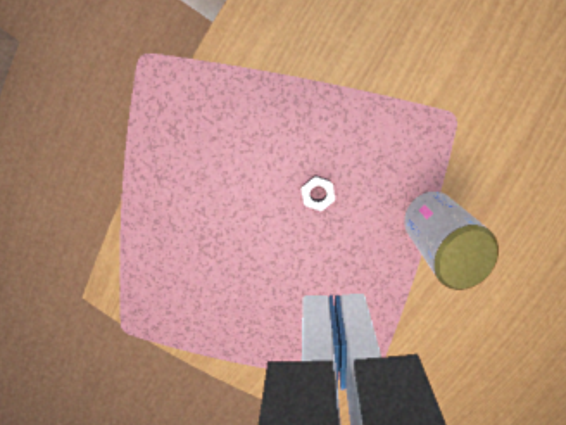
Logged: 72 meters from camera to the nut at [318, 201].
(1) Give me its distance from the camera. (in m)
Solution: I think there's been a mix-up: it looks like 0.421 meters, not 72 meters.
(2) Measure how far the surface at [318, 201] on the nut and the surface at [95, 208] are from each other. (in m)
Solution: ~1.026 meters
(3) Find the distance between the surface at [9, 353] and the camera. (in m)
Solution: ~1.489 meters
